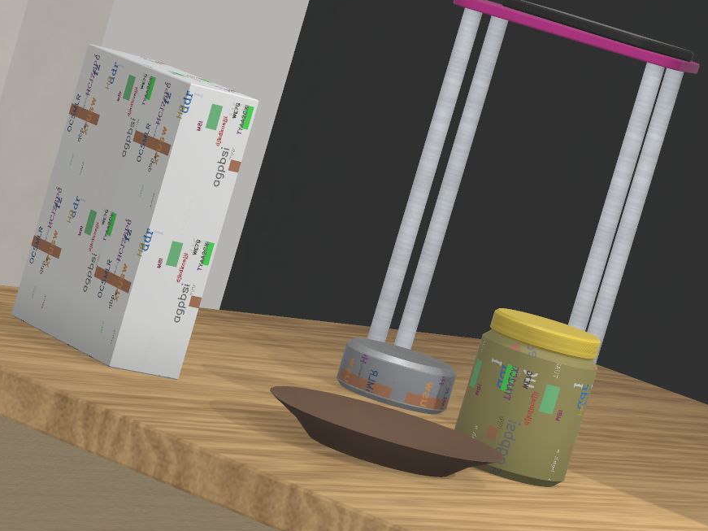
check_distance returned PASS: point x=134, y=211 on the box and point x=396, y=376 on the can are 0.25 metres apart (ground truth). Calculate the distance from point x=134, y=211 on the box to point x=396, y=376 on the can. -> 0.25 metres.
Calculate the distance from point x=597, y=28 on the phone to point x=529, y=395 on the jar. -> About 0.33 metres.
